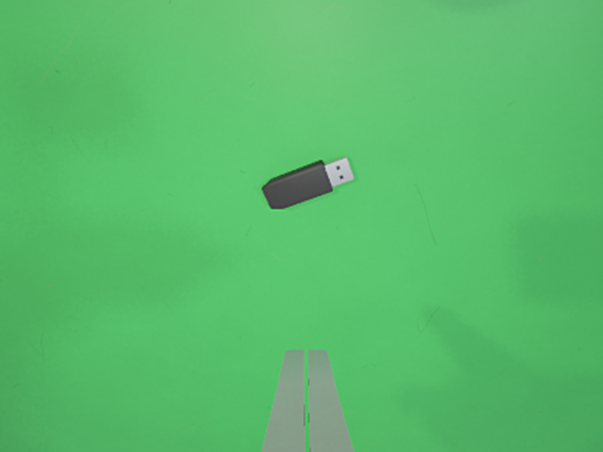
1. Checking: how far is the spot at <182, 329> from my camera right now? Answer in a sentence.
The z-distance from the camera to the spot at <182, 329> is 9.6 in.
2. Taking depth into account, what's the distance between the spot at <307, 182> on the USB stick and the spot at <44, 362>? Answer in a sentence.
In the real scene, the spot at <307, 182> on the USB stick and the spot at <44, 362> are separated by 9.5 in, point to point.
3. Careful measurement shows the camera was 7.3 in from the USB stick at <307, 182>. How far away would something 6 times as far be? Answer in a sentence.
It works out to 43.8 in.
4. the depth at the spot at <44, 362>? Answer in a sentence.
The distance between the lens and the spot at <44, 362> is 10.3 in.
